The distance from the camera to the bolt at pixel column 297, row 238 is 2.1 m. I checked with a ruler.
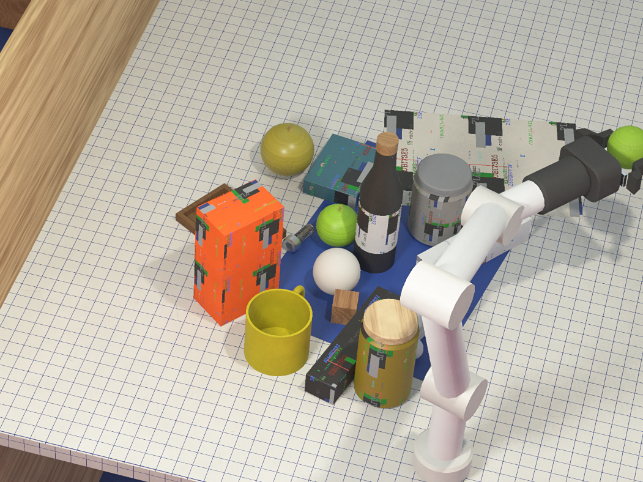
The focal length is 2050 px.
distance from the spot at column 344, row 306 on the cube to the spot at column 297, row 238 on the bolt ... 0.11 m
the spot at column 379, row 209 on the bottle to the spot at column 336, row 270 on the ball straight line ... 0.07 m
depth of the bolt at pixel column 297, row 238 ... 2.1 m
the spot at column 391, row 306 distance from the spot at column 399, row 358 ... 0.05 m
